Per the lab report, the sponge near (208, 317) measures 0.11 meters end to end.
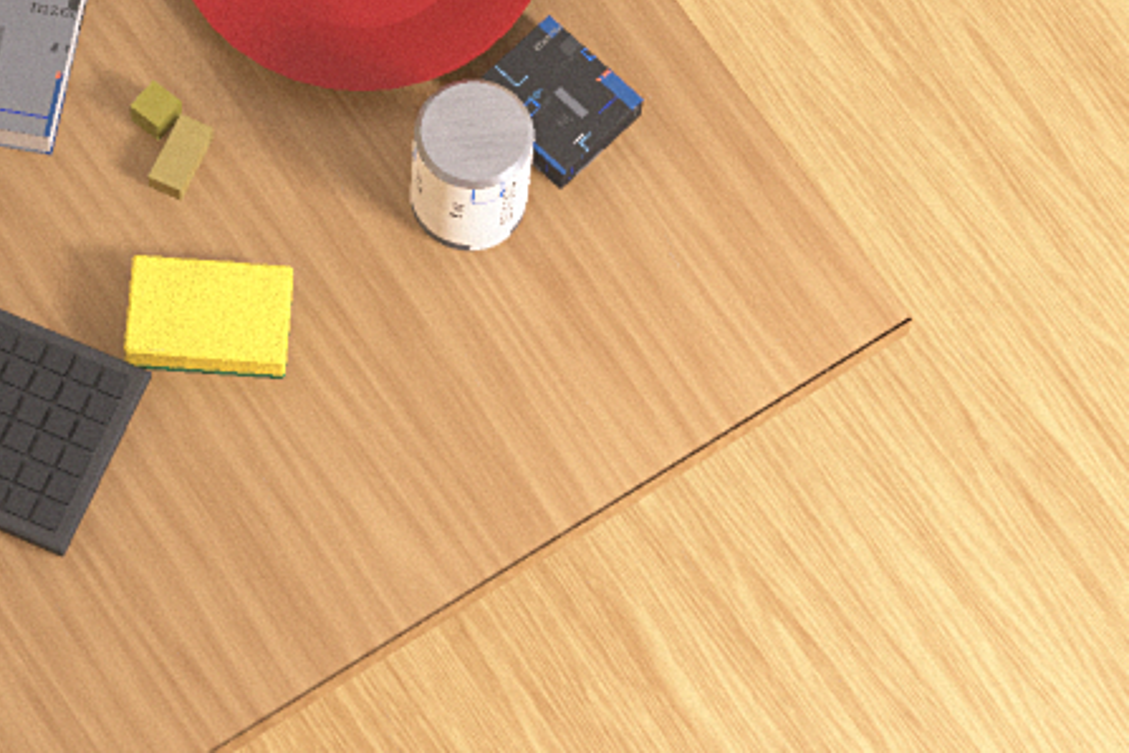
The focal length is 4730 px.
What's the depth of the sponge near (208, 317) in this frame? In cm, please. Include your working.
Physical size = 11.0 cm (as stated)
Opposite edges: (129, 311), (288, 322)
Apparent size = √((288 - 129)² + (322 - 311)²) = 159 px
Distance = focal length × physical size / apparent size = 4730 × 11.0 / 159 = 327.2 cm
